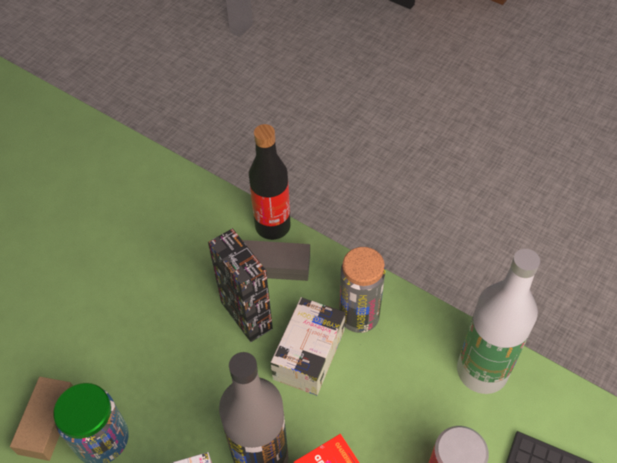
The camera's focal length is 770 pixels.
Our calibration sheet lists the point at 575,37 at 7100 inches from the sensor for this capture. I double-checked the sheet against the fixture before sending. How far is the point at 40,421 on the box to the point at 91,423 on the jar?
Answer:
Roughly 5.1 inches.
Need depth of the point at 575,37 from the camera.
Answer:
I think there's been a mix-up: it looks like 105.8 inches, not 7100 inches.
